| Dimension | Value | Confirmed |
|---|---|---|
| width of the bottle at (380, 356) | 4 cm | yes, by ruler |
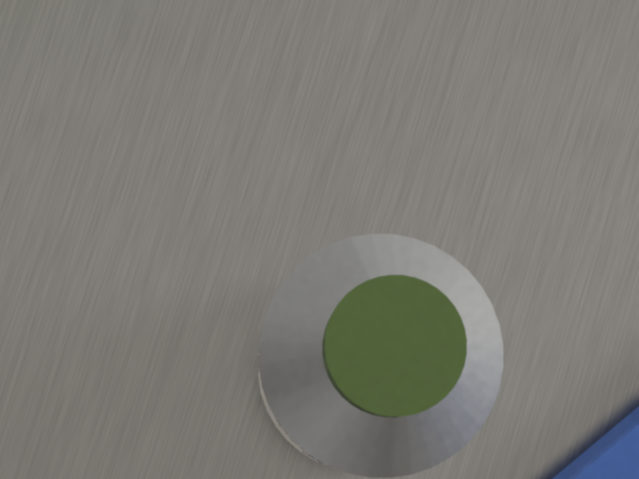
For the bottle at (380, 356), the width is 4 cm.
